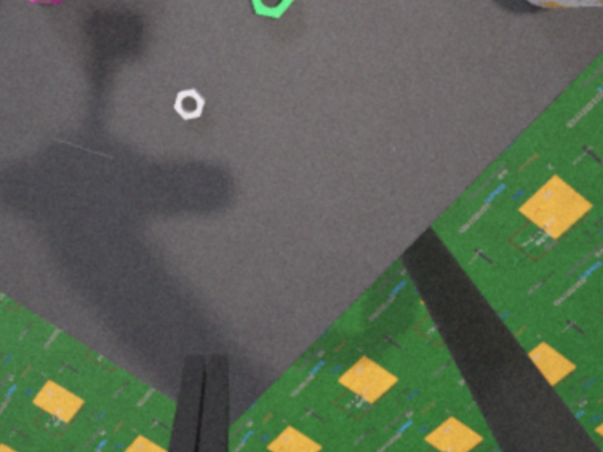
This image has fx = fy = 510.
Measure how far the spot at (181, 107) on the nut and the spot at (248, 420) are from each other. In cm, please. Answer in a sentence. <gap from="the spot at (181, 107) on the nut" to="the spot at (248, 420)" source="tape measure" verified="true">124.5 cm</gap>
The segment joining the spot at (181, 107) on the nut and the spot at (248, 420) has a length of 124.5 cm.
